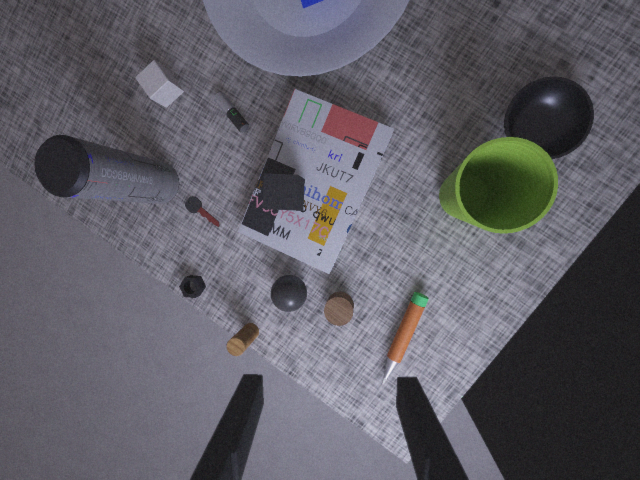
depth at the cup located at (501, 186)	30 centimeters
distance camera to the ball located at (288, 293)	33 centimeters
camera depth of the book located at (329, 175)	33 centimeters
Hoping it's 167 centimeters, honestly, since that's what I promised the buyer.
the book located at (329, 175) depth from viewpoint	33 centimeters
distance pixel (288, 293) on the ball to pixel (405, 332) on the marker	14 centimeters
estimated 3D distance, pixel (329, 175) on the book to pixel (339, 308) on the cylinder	15 centimeters
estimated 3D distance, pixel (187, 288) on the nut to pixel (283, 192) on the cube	19 centimeters
